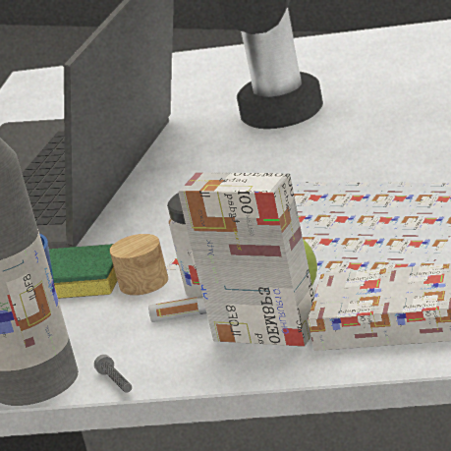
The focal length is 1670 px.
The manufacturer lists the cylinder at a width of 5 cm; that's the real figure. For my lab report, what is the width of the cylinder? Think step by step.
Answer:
Physical span = 5.0 cm (from the question)
So the width is 5.0 cm.
